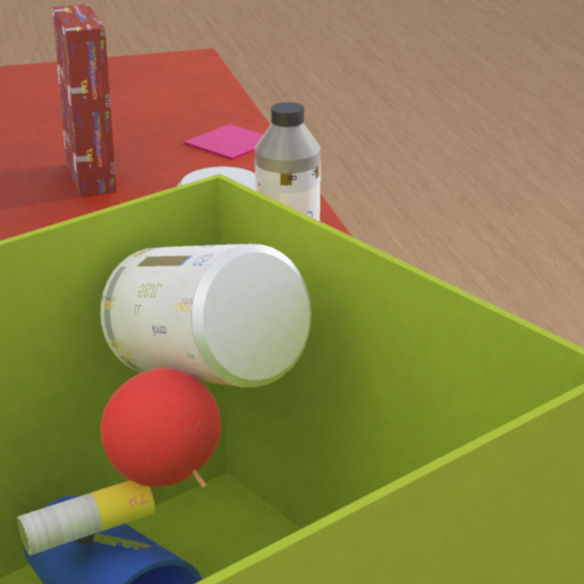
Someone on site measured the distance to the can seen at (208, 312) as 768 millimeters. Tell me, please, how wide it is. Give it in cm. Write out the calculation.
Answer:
Depth = 76.8 cm (from the question)
Endpoints: (205, 246), (205, 381)
Apparent size = 381 − 246 = 135 px
Focal length ≈ 1290 px
Real size = depth × apparent size / focal length = 76.8 × 135 / 1290 = 8.0 cm
